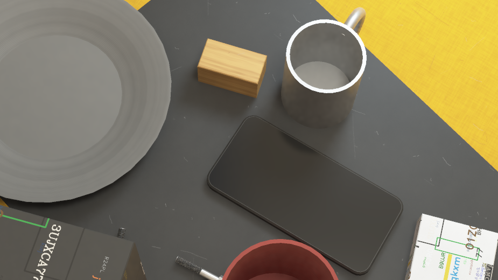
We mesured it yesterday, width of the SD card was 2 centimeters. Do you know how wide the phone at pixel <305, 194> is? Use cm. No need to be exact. 8
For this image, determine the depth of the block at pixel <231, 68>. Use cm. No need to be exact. 90
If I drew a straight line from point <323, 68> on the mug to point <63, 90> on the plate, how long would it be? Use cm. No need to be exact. 23
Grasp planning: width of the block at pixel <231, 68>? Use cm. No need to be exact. 4
